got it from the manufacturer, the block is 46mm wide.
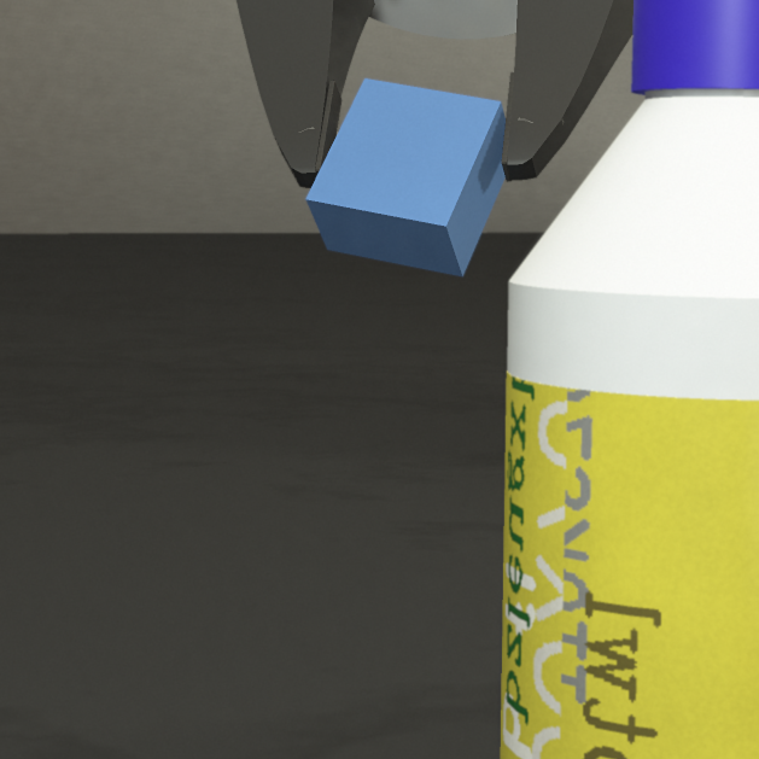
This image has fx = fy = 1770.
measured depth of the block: 457mm.
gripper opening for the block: 46mm.
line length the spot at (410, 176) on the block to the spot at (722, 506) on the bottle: 190mm.
